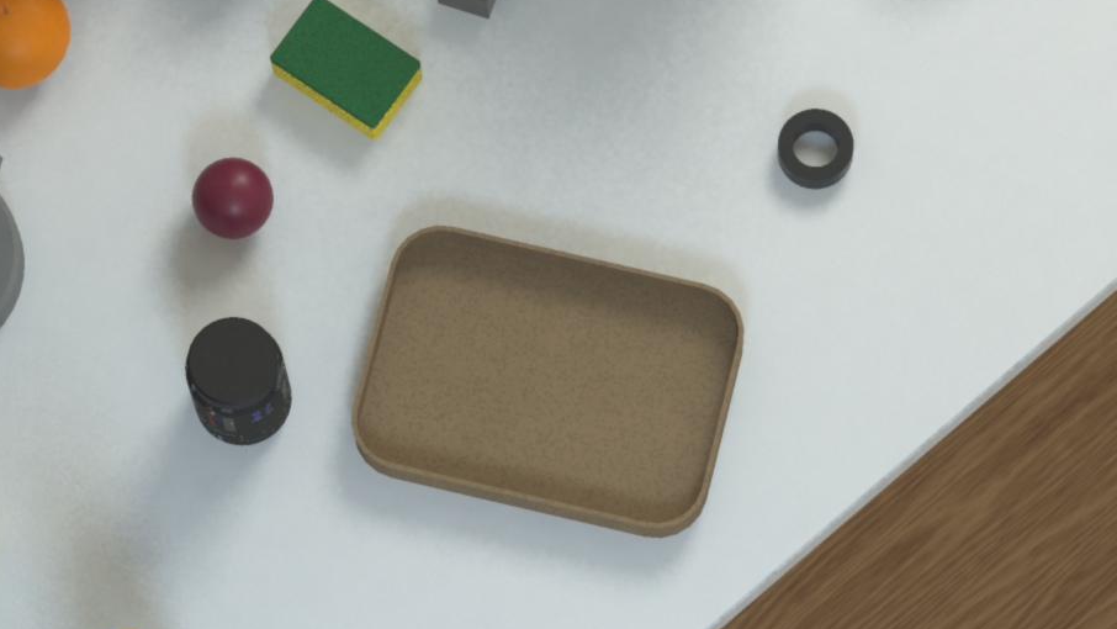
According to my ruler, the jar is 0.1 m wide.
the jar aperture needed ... 0.1 m
